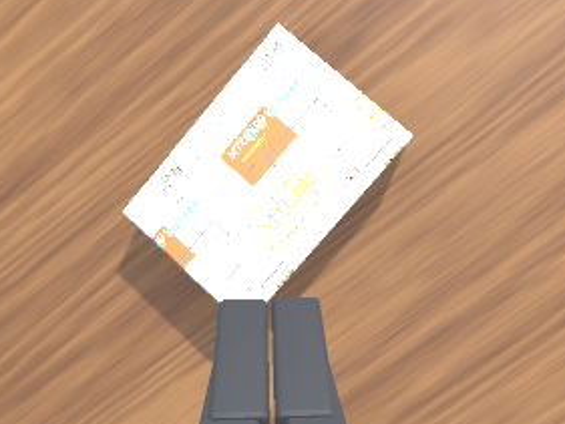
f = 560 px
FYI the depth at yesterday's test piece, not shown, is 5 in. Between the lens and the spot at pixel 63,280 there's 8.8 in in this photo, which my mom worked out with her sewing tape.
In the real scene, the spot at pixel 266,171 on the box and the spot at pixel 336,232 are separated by 1.5 in, point to point.
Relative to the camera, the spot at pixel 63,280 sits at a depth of 8.8 in.
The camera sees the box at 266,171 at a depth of 7.3 in.
